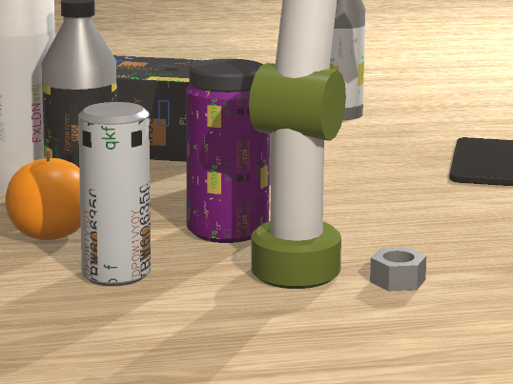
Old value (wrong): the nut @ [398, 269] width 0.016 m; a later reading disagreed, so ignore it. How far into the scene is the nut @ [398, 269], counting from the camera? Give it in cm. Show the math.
True size ≈ 4.3 cm
Edge pixels: (370, 269), (425, 269)
Size in the image = 425 - 370 = 55 px
Focal length ≈ 1220 px
Depth = focal length × true size / size in the image = 1220 × 4.3 / 55 = 95.4 cm
